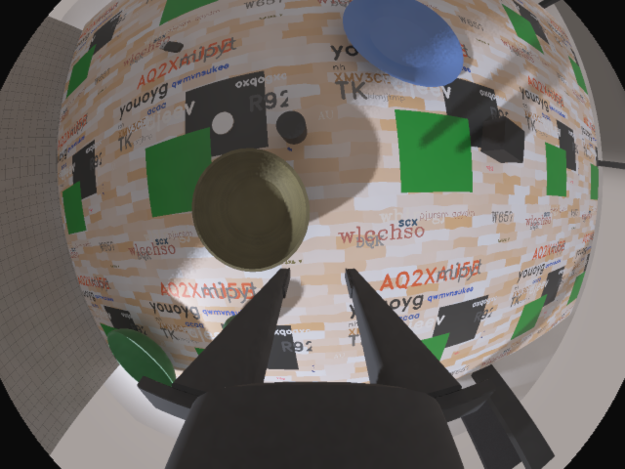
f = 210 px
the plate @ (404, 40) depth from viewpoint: 15.9cm
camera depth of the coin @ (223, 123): 19.3cm
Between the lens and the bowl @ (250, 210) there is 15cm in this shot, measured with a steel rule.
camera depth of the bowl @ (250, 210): 15cm
